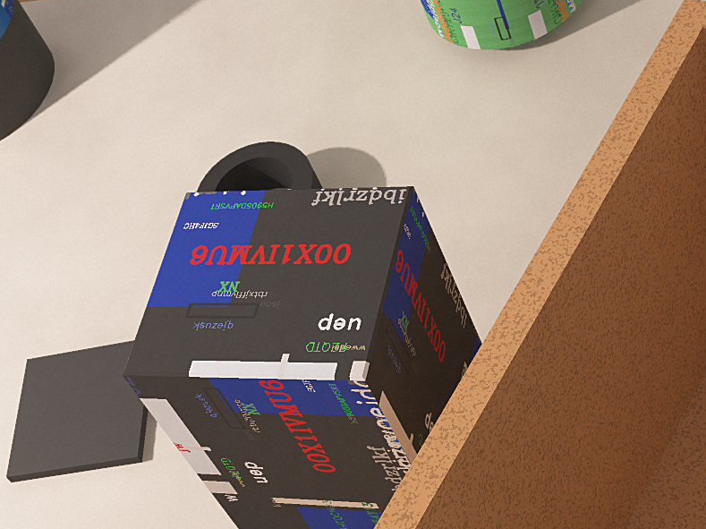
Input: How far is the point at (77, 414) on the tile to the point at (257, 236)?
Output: 167 mm
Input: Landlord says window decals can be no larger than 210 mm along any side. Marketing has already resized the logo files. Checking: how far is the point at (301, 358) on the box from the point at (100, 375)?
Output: 193 mm
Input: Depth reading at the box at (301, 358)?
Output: 405 mm
